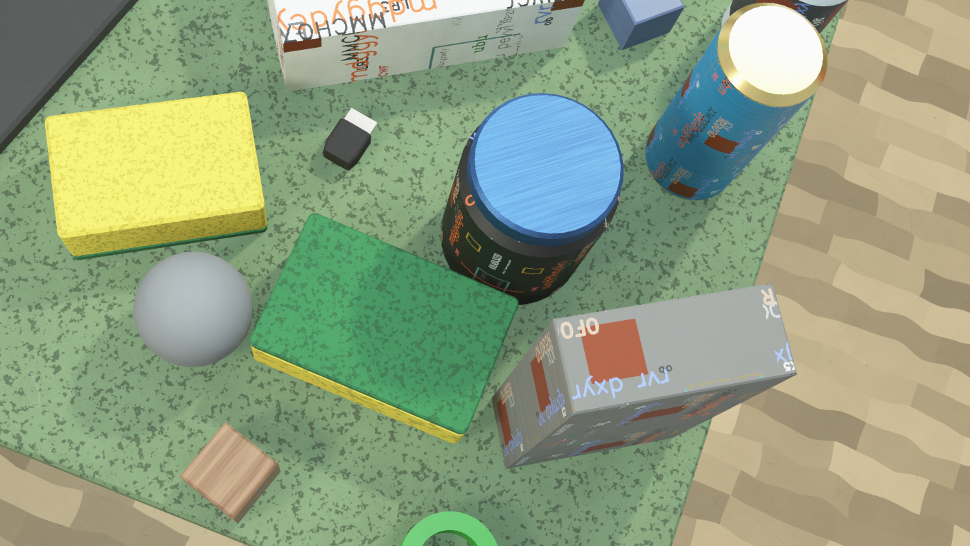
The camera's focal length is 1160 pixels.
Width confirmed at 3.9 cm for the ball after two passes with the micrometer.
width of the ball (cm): 3.9
